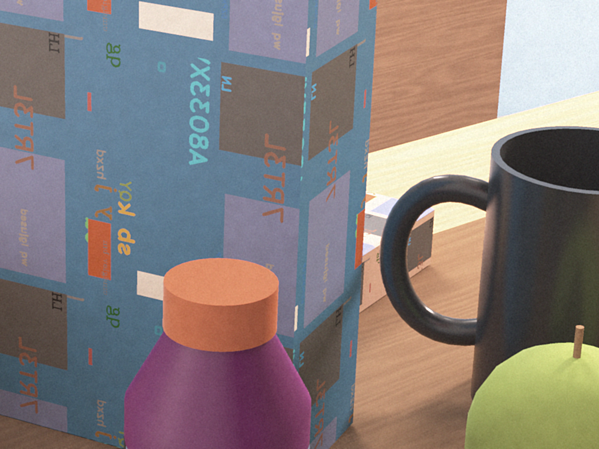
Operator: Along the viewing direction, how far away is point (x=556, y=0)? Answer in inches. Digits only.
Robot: 148.9
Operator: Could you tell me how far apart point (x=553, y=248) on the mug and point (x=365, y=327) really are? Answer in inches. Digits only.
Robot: 4.9
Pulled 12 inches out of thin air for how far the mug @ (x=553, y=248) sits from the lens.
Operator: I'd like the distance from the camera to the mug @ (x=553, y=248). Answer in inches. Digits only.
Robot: 24.1
